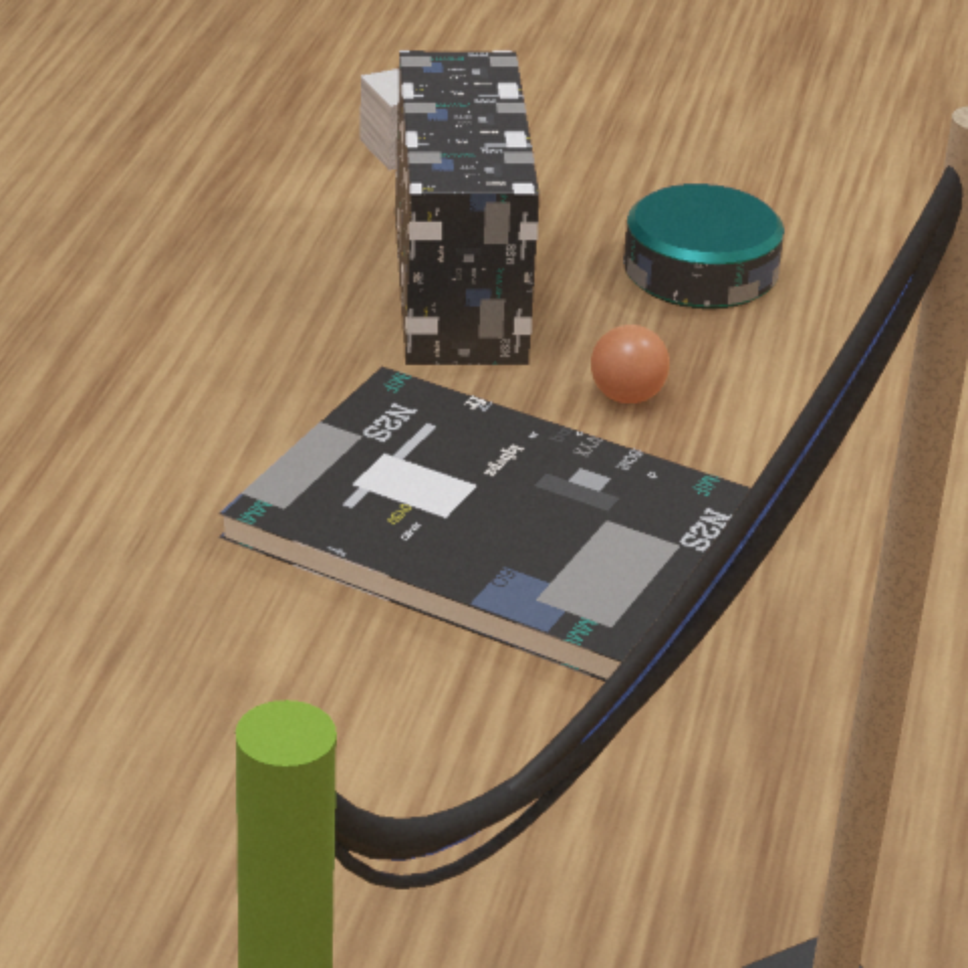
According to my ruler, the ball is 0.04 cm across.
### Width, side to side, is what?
Roughly 0.04 metres. The 0.04 cm figure must have the wrong number or unit.

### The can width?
approx. 0.08 metres

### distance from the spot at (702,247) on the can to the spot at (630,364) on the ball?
approx. 0.12 metres

